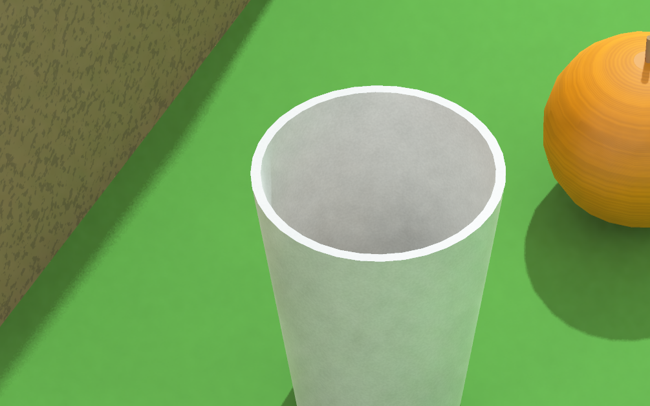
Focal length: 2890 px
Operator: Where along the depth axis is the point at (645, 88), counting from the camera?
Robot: That's 95.6cm.
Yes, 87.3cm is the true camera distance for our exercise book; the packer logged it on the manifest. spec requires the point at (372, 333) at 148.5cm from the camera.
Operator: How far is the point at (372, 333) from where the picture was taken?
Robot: I'd say 87.2cm.
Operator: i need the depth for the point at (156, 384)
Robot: Maybe 94.7cm.
